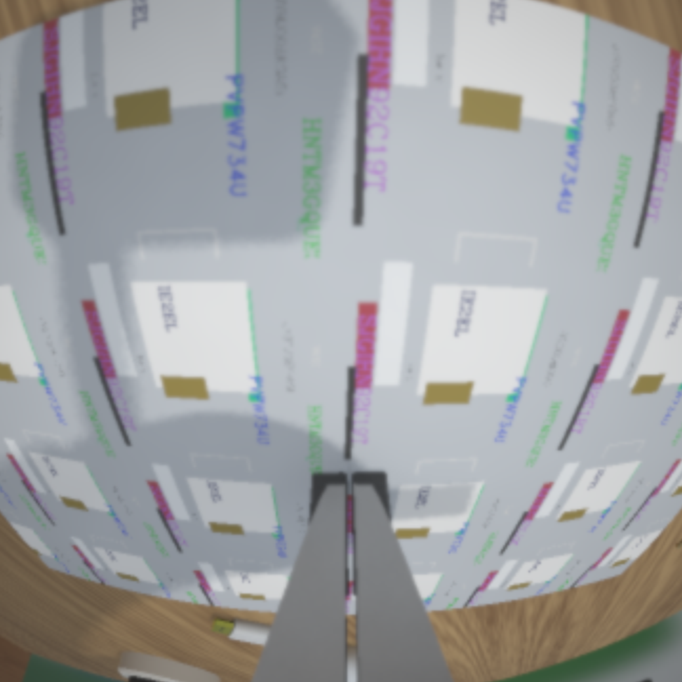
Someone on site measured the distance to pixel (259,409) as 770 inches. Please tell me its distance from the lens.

It looks closer to 3.5 inches, so I'd double-check that 770 inches.

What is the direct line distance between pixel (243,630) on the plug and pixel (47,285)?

Approx. 6.8 inches.

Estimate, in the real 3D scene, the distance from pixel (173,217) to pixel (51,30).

Approx. 1.7 inches.

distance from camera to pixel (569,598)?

Approx. 6.7 inches.

